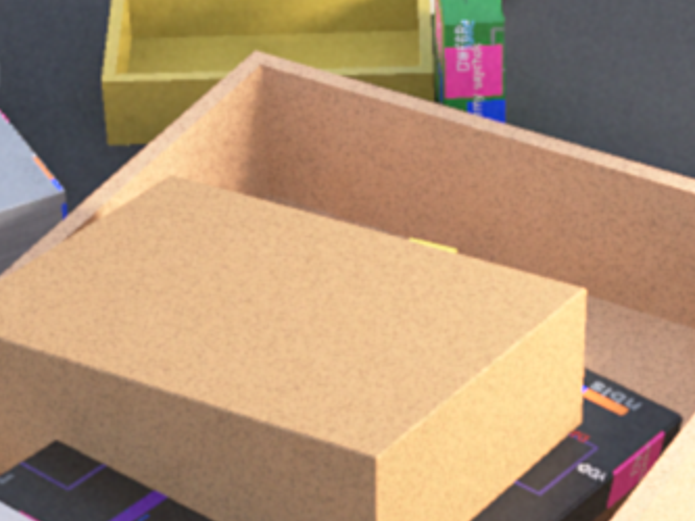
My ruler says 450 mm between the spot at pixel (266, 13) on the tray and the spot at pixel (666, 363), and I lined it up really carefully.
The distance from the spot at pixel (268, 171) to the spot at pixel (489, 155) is 172 mm.
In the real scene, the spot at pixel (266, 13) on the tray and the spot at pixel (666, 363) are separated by 450 mm, point to point.
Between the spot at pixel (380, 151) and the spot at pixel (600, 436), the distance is 298 mm.
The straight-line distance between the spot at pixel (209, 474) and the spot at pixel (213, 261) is 162 mm.
